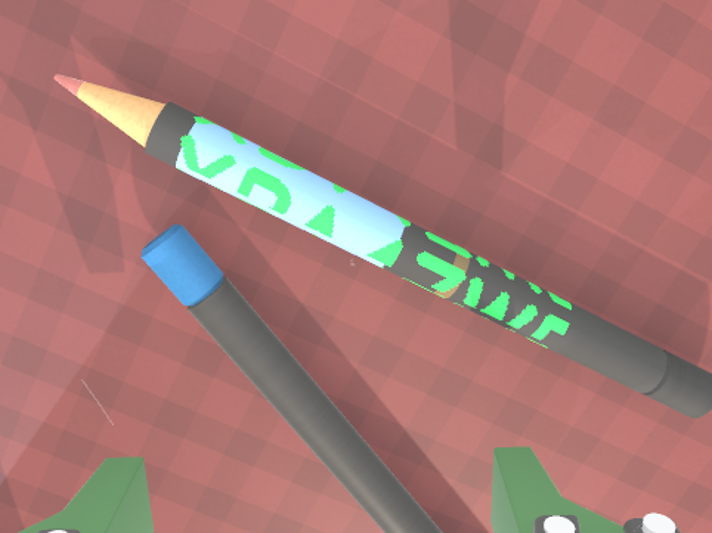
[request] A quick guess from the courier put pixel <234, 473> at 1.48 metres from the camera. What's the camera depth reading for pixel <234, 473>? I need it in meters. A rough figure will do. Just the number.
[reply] 0.15
